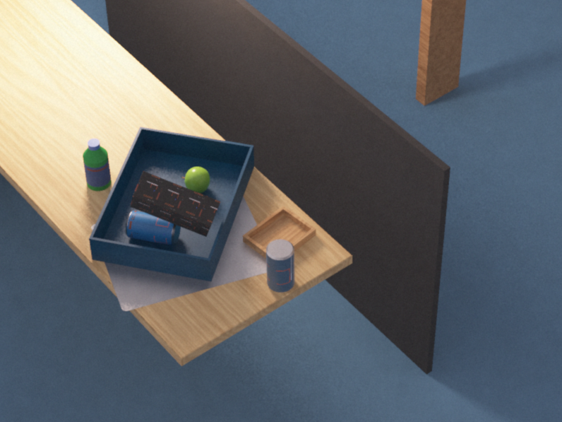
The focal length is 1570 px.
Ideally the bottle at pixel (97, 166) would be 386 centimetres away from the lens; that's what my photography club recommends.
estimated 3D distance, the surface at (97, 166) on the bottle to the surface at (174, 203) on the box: 29 centimetres
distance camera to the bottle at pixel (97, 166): 390 centimetres
